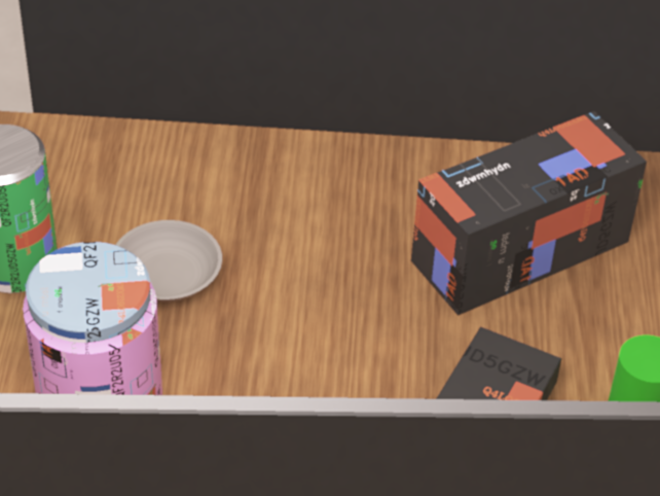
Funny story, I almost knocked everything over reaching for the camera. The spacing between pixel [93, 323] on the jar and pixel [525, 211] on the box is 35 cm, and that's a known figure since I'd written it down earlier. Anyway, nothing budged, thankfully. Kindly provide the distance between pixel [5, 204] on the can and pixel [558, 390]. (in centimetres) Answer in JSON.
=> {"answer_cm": 42.6}
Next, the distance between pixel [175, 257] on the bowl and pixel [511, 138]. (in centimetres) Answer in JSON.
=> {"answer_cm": 45.8}
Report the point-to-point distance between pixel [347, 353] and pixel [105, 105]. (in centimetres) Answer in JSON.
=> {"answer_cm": 50.3}
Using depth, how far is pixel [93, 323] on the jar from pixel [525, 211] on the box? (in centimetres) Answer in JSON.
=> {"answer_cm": 35}
